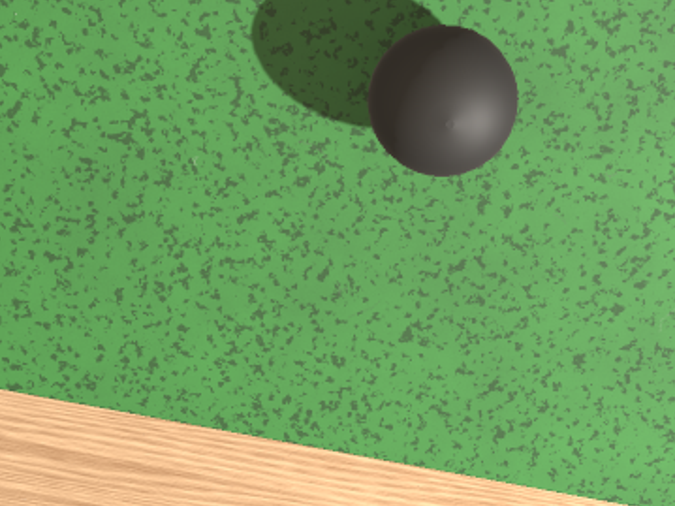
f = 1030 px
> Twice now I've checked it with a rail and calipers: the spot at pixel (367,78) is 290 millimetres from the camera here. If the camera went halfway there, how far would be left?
145 millimetres.
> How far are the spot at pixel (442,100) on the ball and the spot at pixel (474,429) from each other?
131 millimetres.
